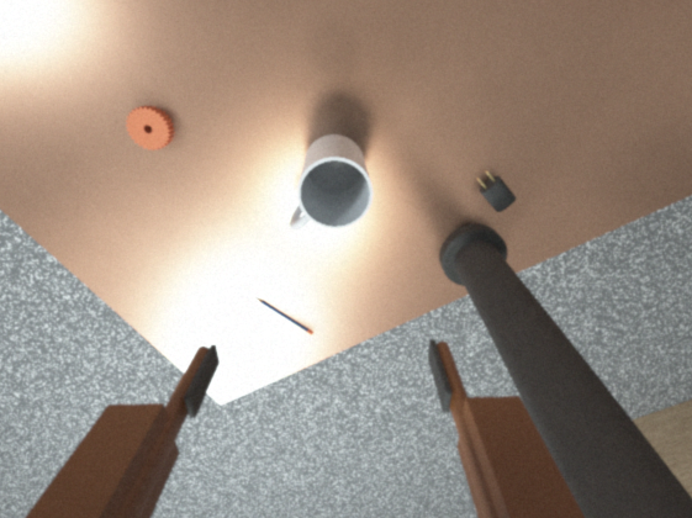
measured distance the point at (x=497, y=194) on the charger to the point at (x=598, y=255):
129.2 centimeters
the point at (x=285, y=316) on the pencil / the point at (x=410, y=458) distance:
189.8 centimeters
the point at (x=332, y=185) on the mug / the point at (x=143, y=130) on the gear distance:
21.4 centimeters
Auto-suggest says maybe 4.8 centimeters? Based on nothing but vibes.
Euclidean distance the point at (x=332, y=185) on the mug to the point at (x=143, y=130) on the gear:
21.4 centimeters
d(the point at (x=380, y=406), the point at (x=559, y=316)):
94.3 centimeters
